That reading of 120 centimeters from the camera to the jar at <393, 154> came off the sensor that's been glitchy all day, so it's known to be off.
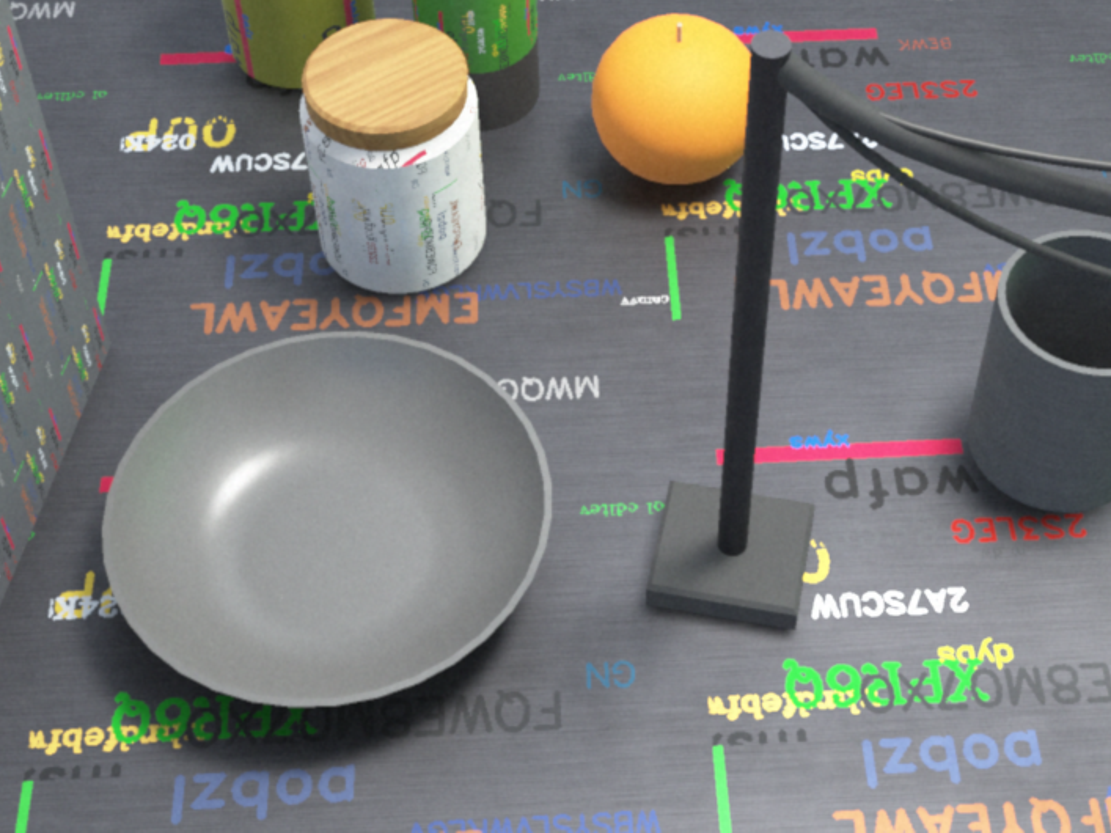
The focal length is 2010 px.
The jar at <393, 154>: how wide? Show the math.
Distance ≈ 87.9 cm
Edges: (308, 162), (479, 149)
Size in pixels = sqrt((479 - 308)^2 + (162 - 149)^2) = 171 px
Actual size = distance * size in pixels / focal length = 87.9 * 171 / 2010 = 7.5 cm
